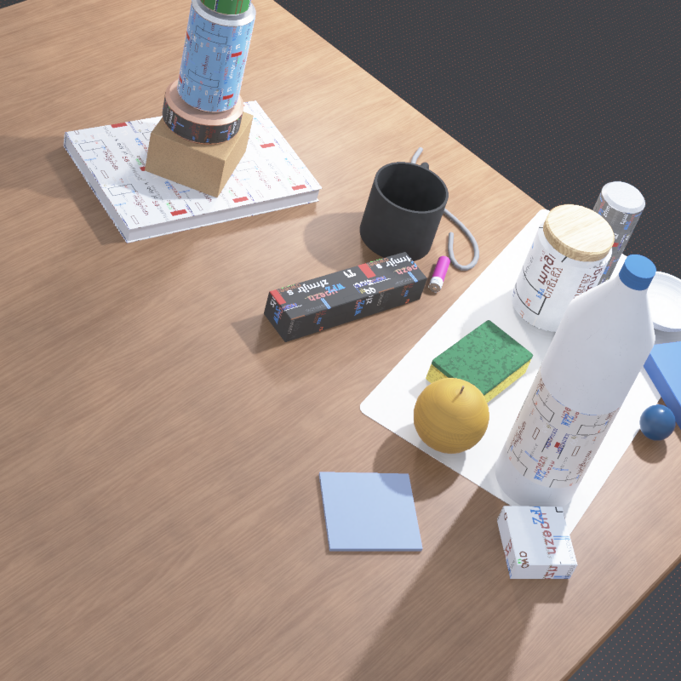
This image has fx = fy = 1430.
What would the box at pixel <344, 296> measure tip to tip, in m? 0.2 m.
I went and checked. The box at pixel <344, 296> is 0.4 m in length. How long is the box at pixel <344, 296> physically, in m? 0.4 m.
